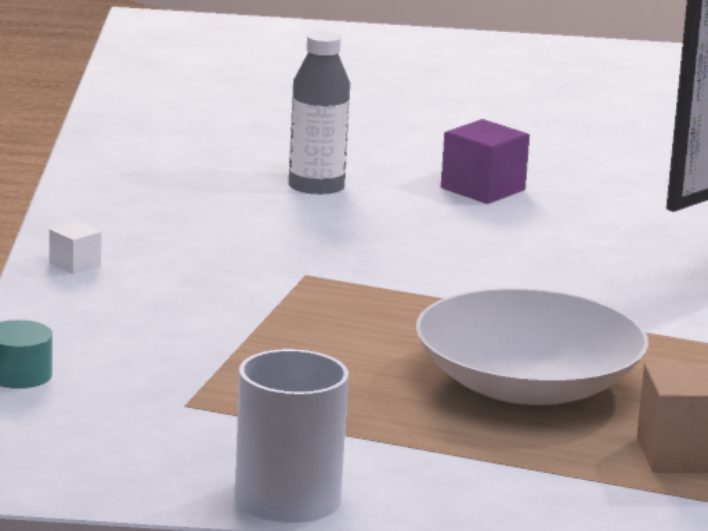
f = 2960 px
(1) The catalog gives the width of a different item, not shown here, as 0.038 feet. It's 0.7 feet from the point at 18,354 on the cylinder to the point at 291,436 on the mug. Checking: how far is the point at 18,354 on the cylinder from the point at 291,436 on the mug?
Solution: 0.7 feet
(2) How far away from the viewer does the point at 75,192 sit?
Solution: 6.3 feet
